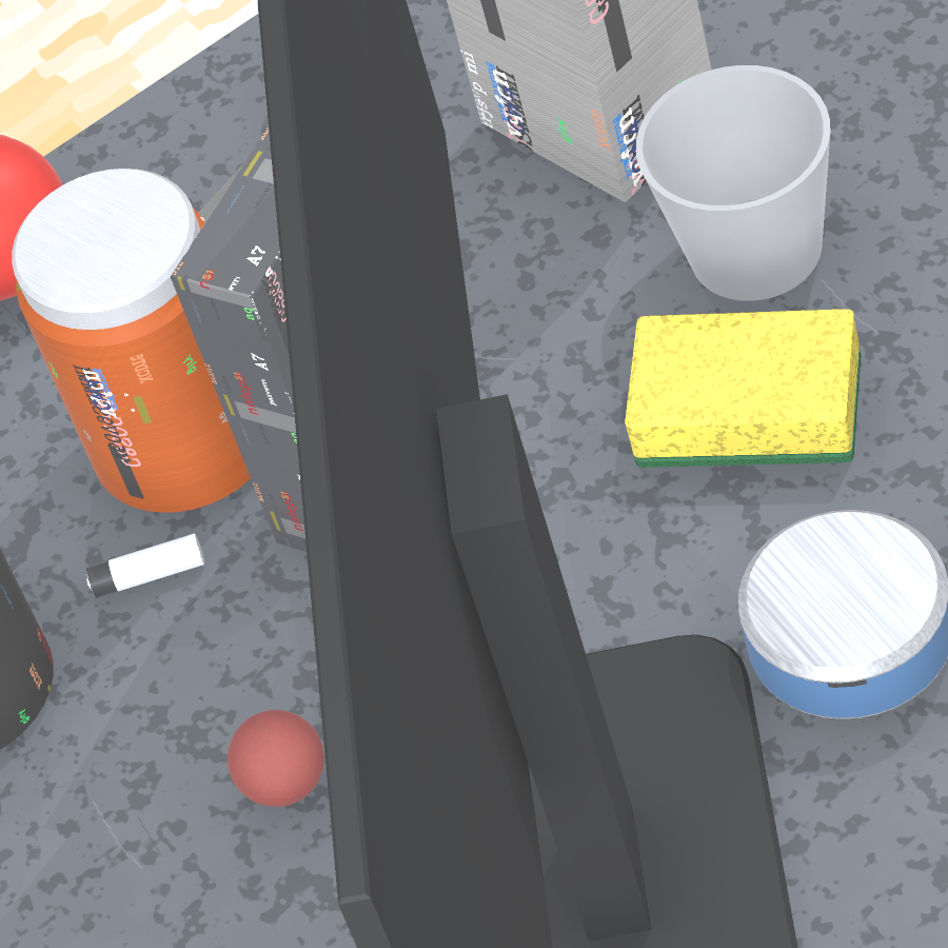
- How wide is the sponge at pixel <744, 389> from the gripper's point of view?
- 0.07 meters.
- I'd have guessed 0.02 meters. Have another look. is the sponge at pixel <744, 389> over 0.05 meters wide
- Yes.
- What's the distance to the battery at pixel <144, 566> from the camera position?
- 1.59 meters.
